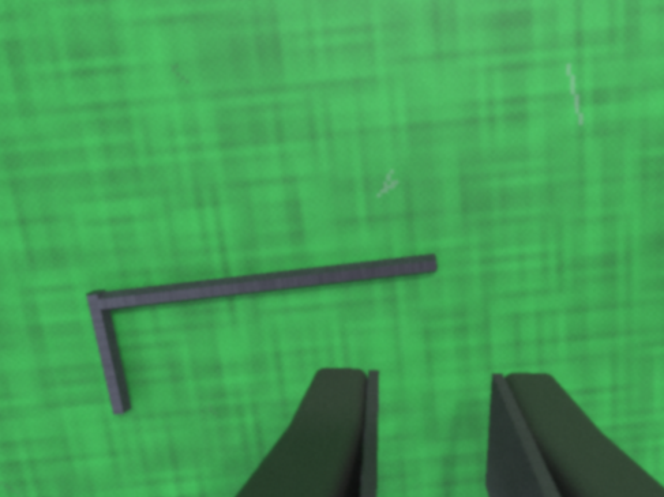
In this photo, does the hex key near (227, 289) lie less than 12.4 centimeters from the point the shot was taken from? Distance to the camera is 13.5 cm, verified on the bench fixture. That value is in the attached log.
no
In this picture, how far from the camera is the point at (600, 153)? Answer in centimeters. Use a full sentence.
Measured from the camera, the point at (600, 153) is 12.7 centimeters away.
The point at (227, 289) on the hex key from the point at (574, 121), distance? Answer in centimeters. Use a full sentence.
The distance from the point at (227, 289) on the hex key to the point at (574, 121) is 8.9 centimeters.
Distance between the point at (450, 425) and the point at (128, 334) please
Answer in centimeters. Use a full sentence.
Measured in 3D, the distance from the point at (450, 425) to the point at (128, 334) is 8.4 centimeters.
